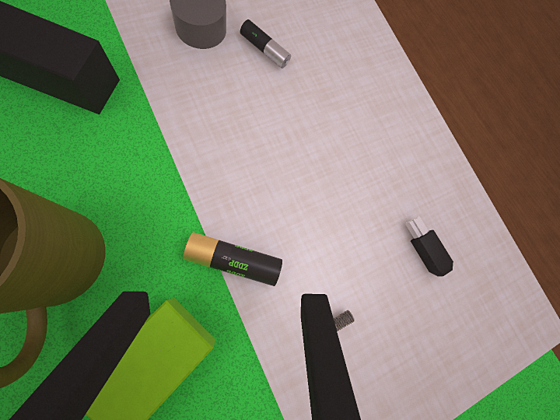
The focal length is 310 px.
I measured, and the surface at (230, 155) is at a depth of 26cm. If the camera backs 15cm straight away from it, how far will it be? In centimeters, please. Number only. 41
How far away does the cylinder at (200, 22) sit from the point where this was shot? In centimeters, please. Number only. 25.4
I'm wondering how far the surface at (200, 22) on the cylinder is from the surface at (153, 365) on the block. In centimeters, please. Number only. 26
